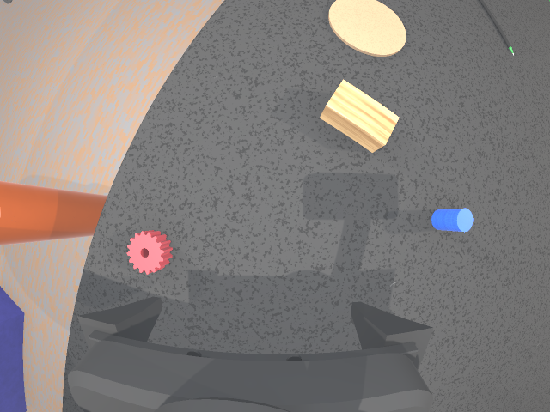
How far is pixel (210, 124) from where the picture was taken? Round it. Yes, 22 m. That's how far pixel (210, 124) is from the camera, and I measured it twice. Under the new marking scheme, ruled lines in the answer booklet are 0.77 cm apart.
About 22 cm, going by the photo. Is 22 m a typo?

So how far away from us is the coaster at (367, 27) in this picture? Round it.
It's about 23 cm away.

